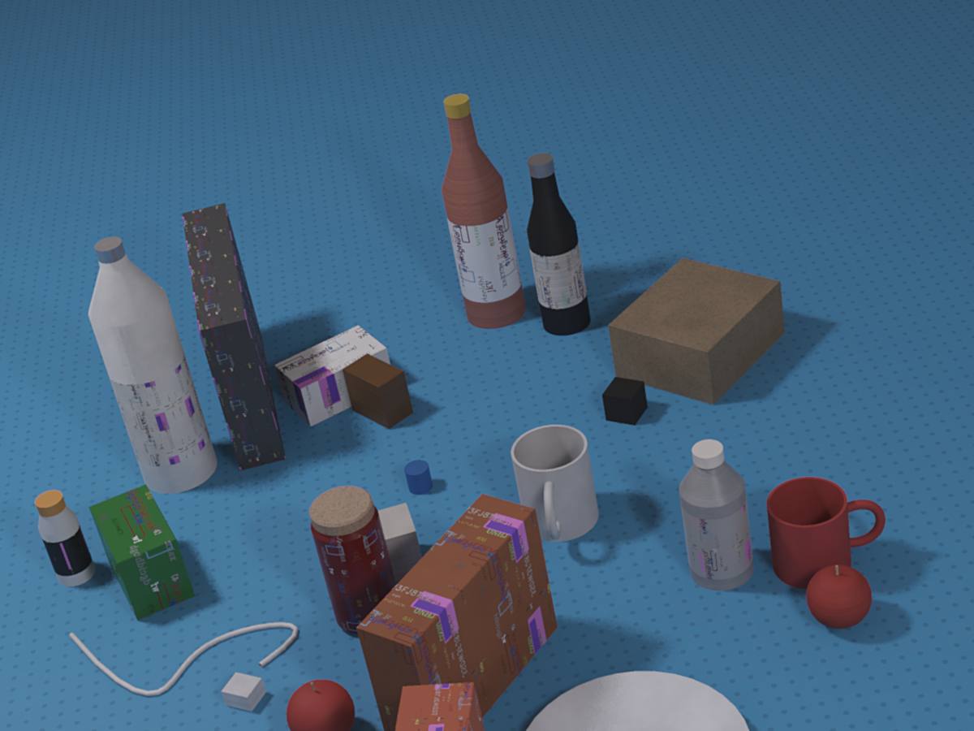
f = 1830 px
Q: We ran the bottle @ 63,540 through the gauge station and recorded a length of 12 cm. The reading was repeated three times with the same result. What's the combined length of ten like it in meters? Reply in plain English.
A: It works out to 1.2 metres.
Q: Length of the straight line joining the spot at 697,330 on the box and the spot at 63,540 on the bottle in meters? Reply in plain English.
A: The distance from the spot at 697,330 on the box to the spot at 63,540 on the bottle is 0.79 metres.
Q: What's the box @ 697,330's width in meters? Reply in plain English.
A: The span of the box @ 697,330 from edge to edge is 0.19 metres.
